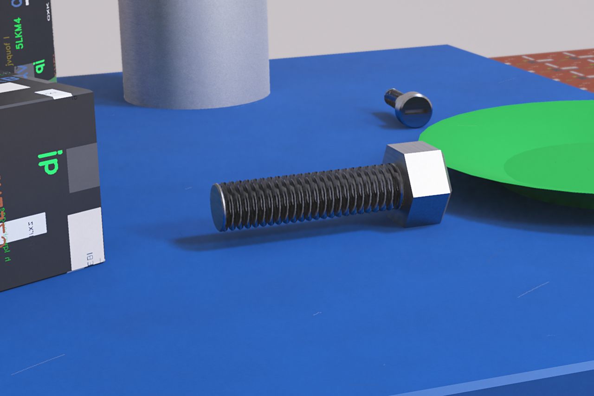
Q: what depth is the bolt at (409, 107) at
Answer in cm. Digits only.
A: 69.9
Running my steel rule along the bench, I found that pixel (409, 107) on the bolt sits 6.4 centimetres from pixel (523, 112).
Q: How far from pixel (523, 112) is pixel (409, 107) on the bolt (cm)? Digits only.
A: 6.4
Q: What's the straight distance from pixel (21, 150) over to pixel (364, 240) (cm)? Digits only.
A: 14
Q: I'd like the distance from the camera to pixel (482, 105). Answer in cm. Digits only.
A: 75.6
